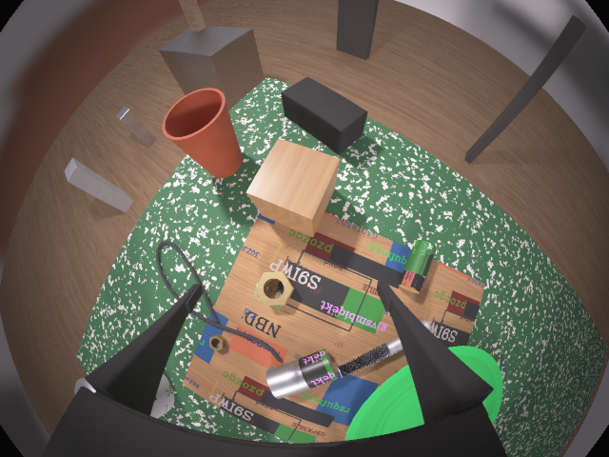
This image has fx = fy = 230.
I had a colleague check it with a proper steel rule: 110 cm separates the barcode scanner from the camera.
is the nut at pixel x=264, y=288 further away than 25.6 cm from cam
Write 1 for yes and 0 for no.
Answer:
0
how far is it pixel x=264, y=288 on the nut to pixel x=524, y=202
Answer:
The Euclidean distance from pixel x=264, y=288 on the nut to pixel x=524, y=202 measures 206.4 cm.
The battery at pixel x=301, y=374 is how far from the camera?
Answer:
Along the camera's viewing axis, the battery at pixel x=301, y=374 is 17.1 cm out.
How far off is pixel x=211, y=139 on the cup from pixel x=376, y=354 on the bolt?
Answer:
The 3D distance between pixel x=376, y=354 on the bolt and pixel x=211, y=139 on the cup comes to 25.5 cm.
